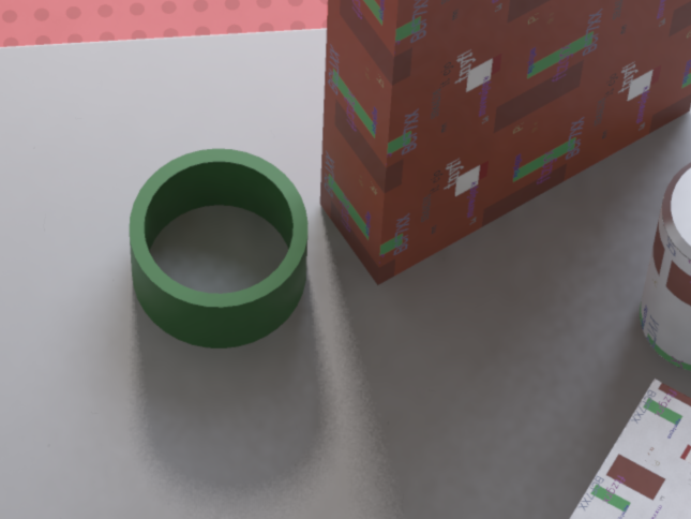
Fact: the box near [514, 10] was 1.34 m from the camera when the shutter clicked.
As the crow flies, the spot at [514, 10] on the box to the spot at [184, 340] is 0.22 m.
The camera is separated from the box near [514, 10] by 1.34 m.
